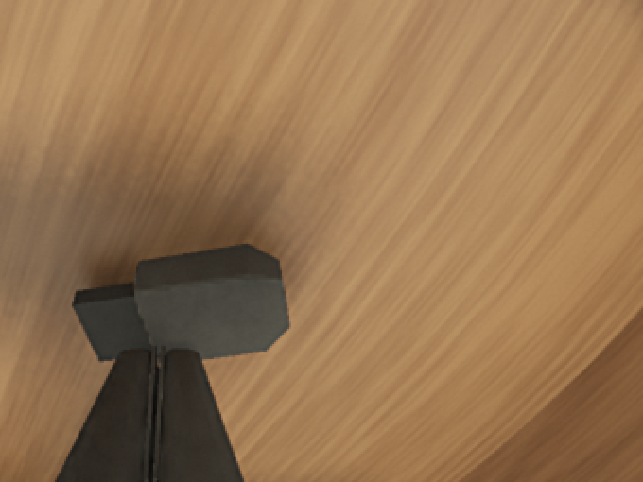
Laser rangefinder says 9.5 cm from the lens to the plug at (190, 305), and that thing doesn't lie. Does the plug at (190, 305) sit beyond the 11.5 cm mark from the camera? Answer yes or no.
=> No
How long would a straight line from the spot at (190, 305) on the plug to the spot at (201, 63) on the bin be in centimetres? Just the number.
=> 3.7
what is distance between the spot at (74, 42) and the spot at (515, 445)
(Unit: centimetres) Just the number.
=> 13.4
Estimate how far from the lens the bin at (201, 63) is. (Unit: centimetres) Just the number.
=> 8.1
